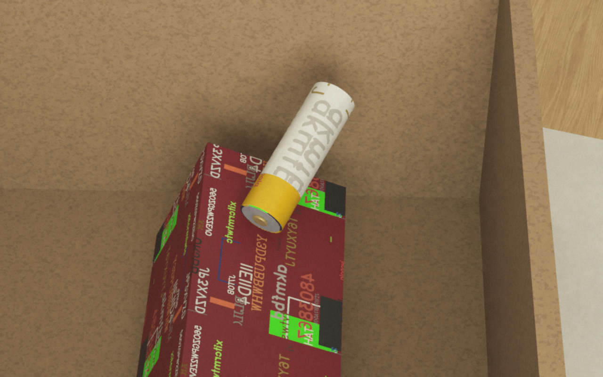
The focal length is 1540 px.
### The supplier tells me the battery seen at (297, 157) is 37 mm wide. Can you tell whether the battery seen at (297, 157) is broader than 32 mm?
Yes

